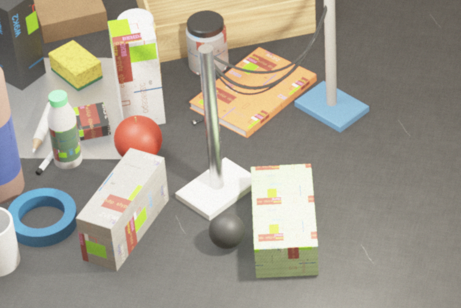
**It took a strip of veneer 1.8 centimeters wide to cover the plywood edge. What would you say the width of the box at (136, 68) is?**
7 centimeters

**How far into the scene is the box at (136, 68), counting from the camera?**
263 centimeters

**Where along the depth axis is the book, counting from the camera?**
271 centimeters

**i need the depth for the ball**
244 centimeters

